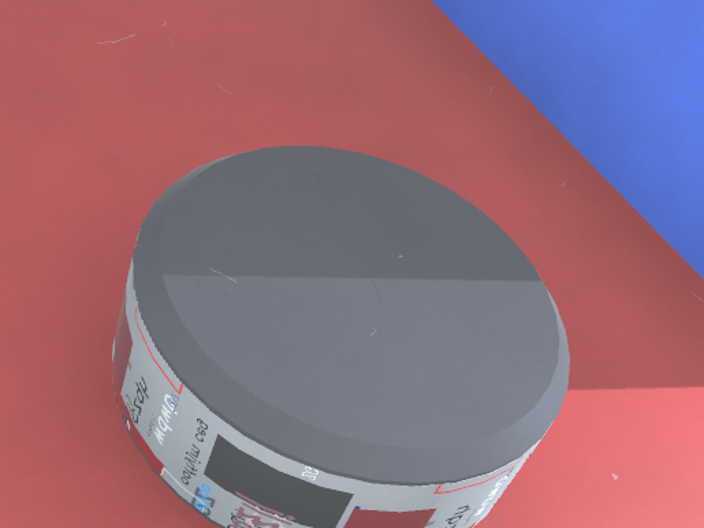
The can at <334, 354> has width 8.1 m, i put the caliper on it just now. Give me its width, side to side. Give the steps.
8.1 m can't be right, so I'll go by the picture.
Depth ≈ 19.2 cm
Edge pixels: (140, 228), (513, 477)
Apparent size = √((513 - 140)² + (477 - 228)²) = 448 px
Focal length ≈ 1070 px
True size = depth × apparent size / focal length = 19.2 × 448 / 1070 = 8.0 cm
